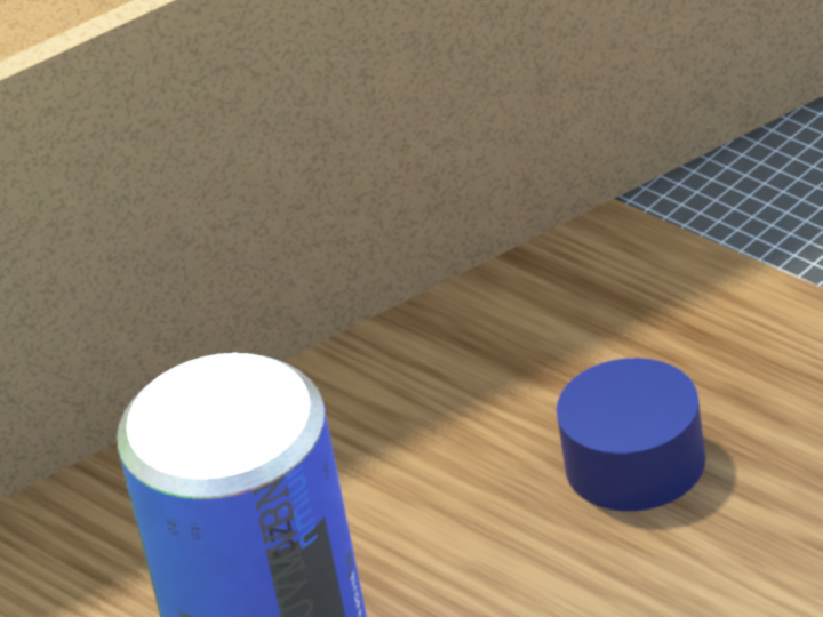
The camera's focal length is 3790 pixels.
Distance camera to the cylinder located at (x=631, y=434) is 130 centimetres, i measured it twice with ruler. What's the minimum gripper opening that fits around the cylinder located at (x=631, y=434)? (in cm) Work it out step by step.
Depth ≈ 130.0 cm, as given
Edges: (562, 444), (701, 424)
Size in the image = √((701 - 562)² + (444 - 424)²) = 140 px
True size = depth × size in the image / focal length = 130.0 × 140 / 3790 = 4.8 cm
